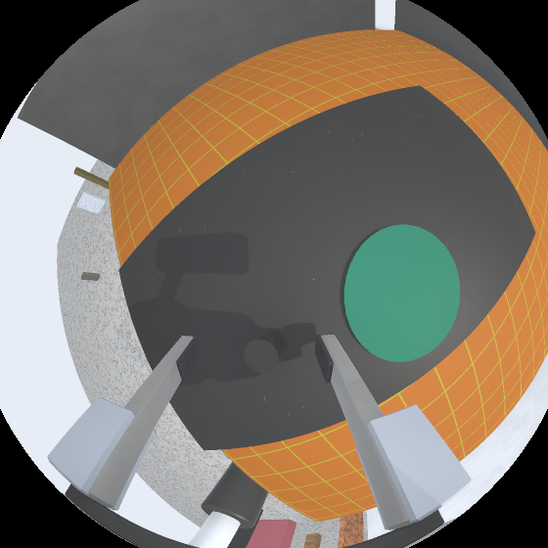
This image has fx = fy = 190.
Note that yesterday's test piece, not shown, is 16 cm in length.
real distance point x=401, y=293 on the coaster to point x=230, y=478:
37 cm
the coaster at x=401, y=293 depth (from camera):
10.8 cm
